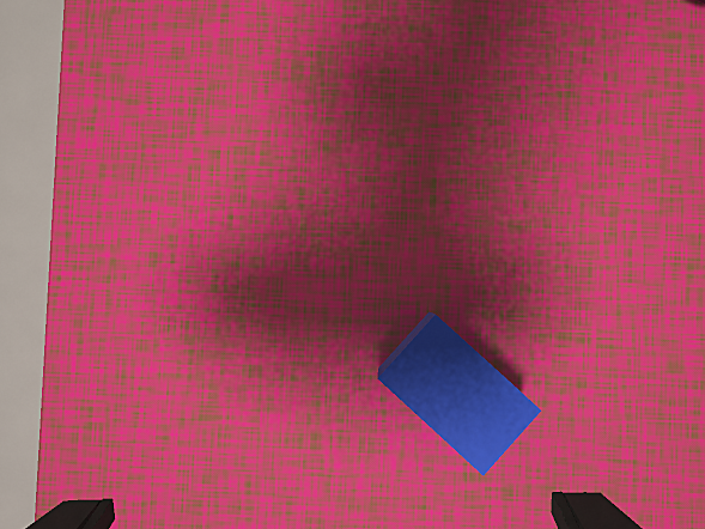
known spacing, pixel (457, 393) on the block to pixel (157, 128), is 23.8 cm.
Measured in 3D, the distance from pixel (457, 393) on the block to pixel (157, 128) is 23.8 cm.
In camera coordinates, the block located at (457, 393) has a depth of 34.5 cm.
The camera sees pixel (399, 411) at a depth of 39.6 cm.
